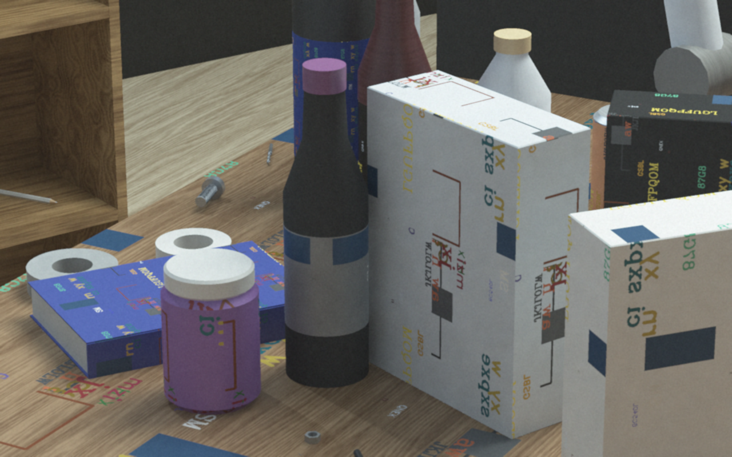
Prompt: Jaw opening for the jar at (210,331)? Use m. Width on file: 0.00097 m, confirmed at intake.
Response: That 0.00097 m doesn't fit this picture. I'd estimate 0.07 m.

